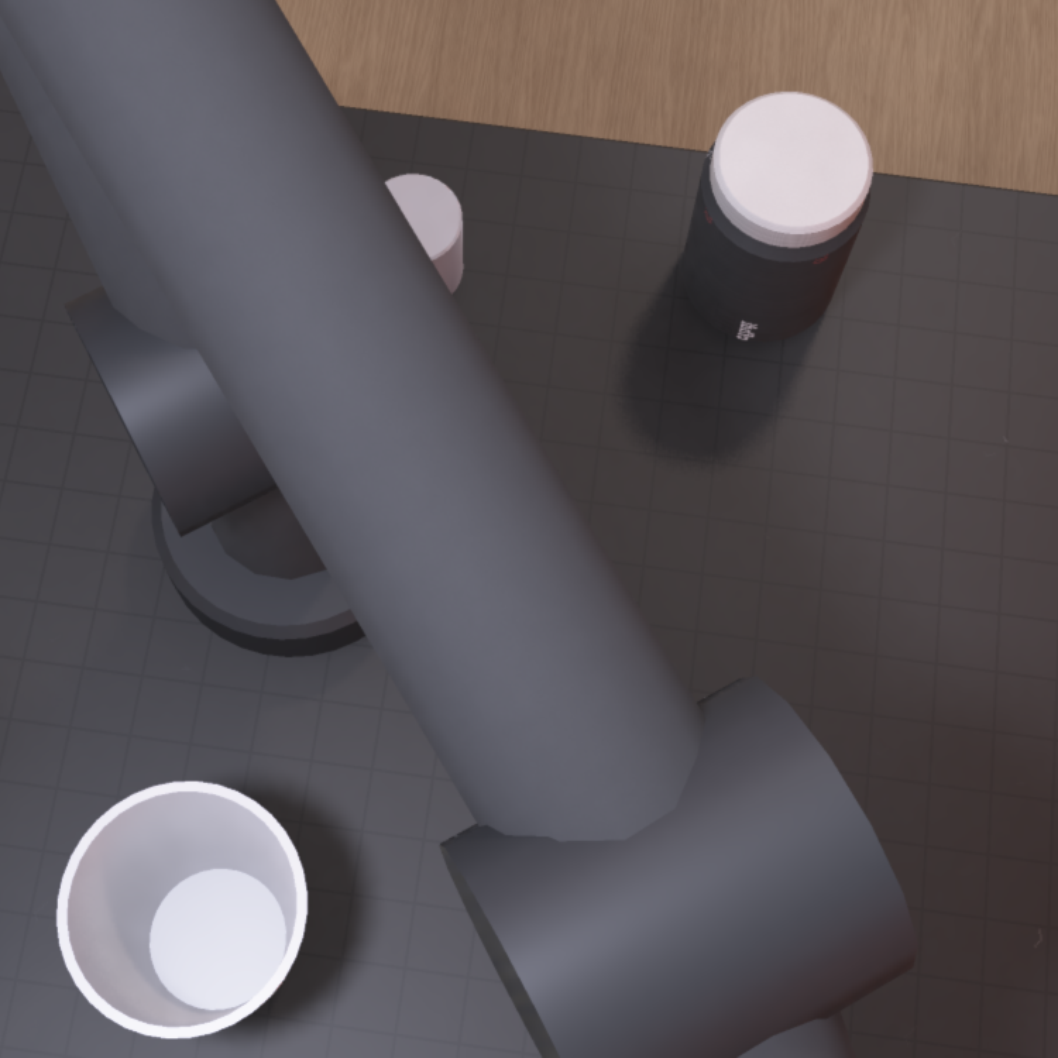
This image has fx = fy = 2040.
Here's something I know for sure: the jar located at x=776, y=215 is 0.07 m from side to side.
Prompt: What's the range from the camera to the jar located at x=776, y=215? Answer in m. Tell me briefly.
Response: 0.85 m from the camera.

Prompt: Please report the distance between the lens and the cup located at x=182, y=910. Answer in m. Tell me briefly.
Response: It's 0.86 m away.

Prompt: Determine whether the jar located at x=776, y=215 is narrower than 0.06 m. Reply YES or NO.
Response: NO.

